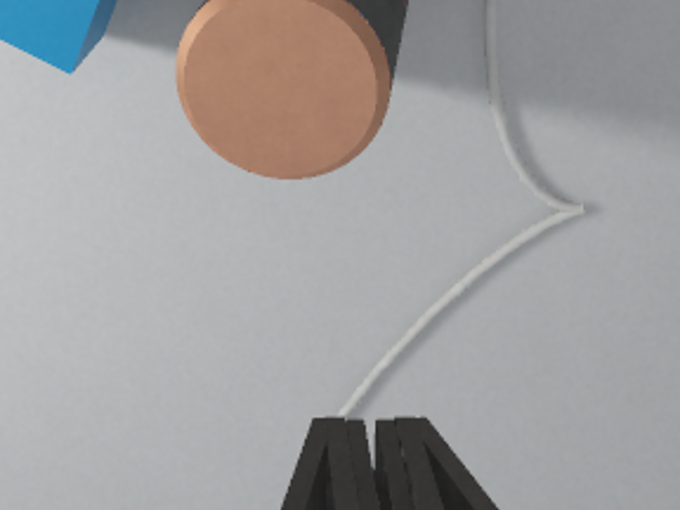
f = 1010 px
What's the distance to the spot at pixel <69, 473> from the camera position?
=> About 0.623 m.
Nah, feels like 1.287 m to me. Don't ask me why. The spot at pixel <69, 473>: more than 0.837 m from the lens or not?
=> no
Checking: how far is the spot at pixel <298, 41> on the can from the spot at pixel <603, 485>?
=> About 0.347 m.
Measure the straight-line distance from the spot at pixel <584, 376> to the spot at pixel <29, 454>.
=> Close to 0.336 m.
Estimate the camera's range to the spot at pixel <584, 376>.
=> Somewhere near 0.529 m.
